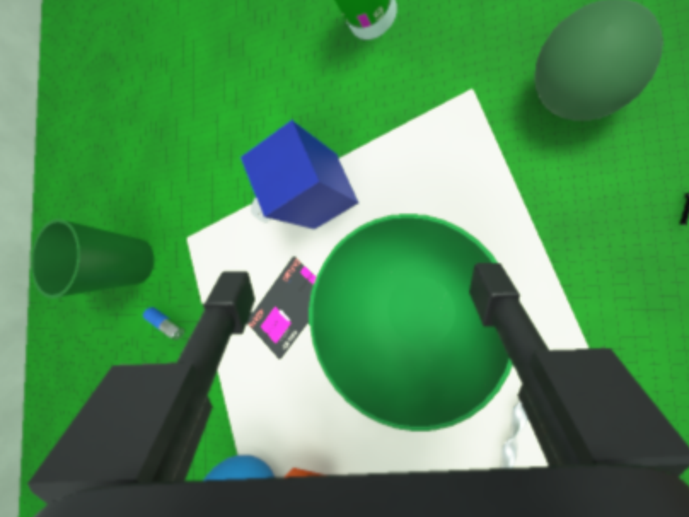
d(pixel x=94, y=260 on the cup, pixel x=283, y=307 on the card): 0.19 metres
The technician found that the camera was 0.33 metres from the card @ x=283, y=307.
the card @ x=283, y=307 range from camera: 0.33 metres
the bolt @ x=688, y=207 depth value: 0.2 metres
